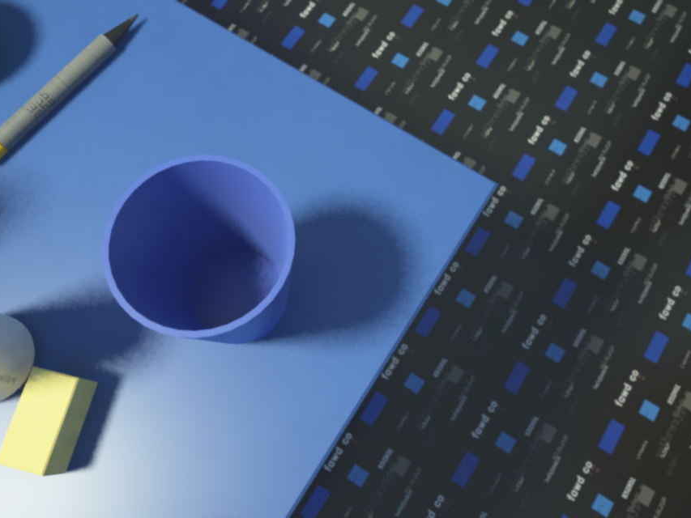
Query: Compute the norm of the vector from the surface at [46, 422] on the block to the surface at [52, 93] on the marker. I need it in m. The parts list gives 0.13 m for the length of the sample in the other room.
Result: Close to 0.216 m.
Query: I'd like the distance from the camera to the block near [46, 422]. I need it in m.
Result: Close to 0.322 m.
